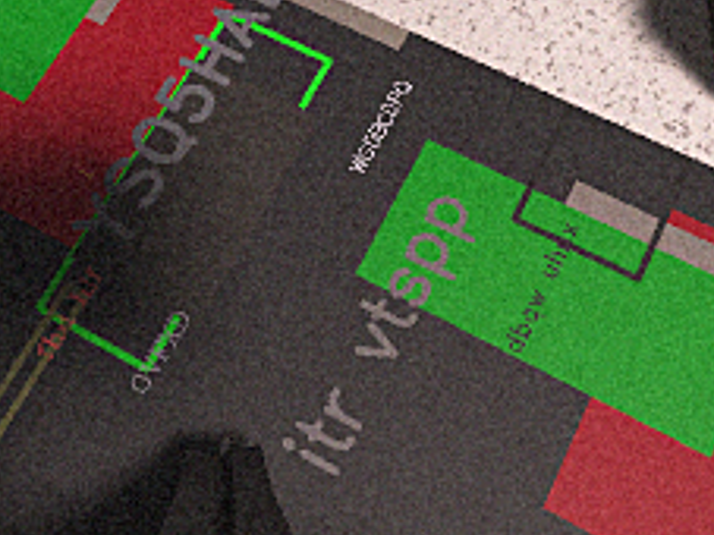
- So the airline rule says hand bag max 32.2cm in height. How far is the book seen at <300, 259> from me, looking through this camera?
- 15.3cm
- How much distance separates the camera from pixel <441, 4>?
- 19.1cm
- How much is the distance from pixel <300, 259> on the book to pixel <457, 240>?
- 2.7cm
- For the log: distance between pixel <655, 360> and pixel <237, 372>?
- 6.8cm
